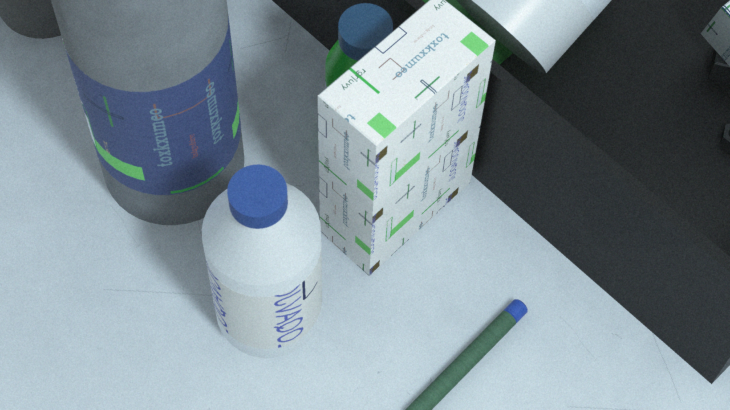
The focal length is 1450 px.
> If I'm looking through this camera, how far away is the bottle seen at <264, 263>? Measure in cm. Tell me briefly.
Roughly 74 centimetres.
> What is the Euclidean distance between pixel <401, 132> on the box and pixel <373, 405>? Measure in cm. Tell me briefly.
~18 centimetres
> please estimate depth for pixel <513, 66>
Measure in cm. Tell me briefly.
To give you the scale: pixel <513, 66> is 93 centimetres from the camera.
I'll go with the given 93 centimetres.
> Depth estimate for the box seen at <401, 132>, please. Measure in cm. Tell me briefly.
The camera is 74 centimetres from the box seen at <401, 132>.
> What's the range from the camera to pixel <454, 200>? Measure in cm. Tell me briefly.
It's 89 centimetres away.
